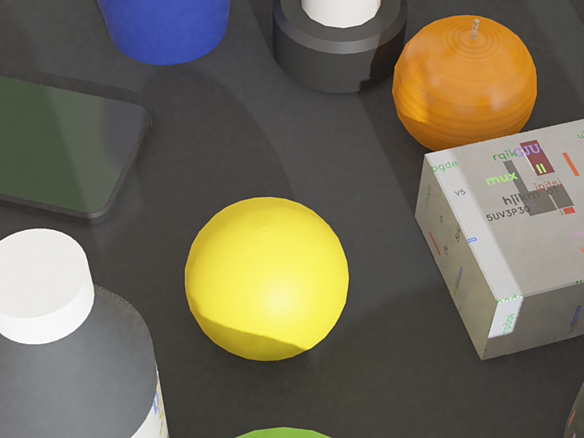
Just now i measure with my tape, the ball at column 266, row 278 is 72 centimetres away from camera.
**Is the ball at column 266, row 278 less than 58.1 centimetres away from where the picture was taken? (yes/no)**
no

